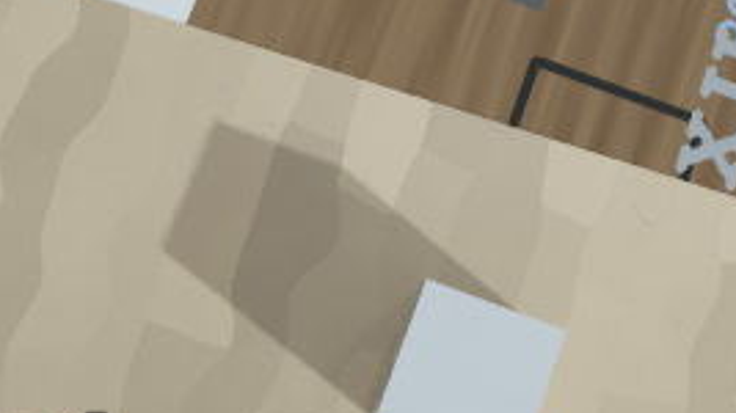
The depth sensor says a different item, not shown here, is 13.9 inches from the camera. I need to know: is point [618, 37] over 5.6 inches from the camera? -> yes
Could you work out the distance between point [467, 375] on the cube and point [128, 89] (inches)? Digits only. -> 3
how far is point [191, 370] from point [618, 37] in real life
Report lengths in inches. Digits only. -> 3.6
